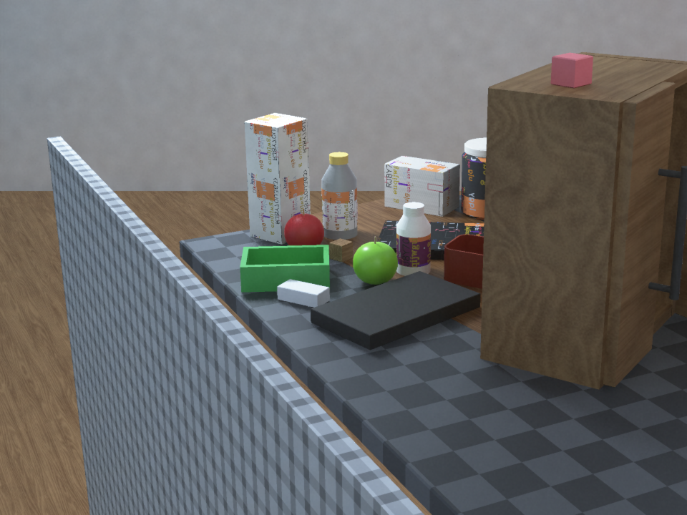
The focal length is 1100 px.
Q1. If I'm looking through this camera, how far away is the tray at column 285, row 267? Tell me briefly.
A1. Looks like 154.4 centimetres.

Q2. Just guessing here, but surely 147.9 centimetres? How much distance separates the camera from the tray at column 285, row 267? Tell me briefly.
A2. It's roughly 154.4 centimetres from the lens.

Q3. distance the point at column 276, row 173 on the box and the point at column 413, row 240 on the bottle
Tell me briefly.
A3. ~26.1 centimetres

